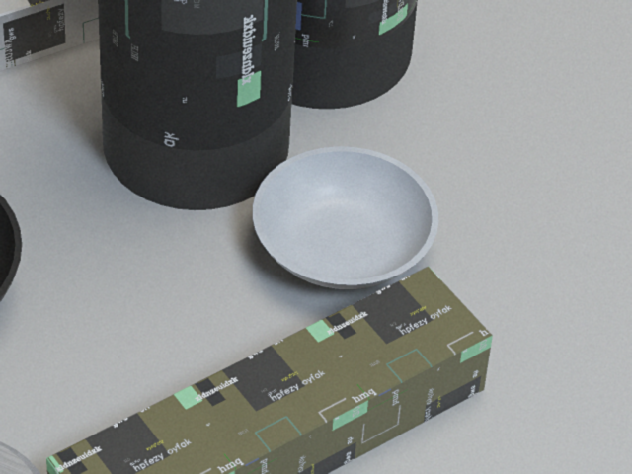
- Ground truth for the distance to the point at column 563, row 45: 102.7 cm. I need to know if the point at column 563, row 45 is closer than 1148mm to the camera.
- yep
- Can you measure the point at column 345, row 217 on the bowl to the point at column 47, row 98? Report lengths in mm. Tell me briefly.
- I get 137mm.
